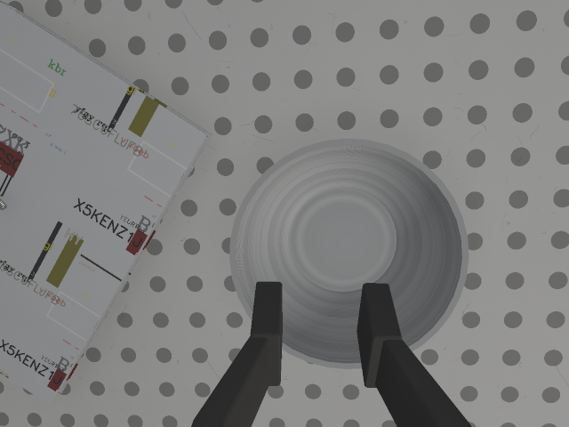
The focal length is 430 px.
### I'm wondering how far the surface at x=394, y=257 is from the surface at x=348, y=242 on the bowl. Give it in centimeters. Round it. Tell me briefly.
Estimated: 3 cm.

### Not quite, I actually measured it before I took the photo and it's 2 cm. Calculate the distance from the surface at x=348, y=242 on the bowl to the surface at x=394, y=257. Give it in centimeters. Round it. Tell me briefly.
I get 2 cm.

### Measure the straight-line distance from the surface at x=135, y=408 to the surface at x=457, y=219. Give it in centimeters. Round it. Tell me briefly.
It comes to 17 cm.

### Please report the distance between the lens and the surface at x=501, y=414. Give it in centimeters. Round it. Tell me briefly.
It's 19 cm away.

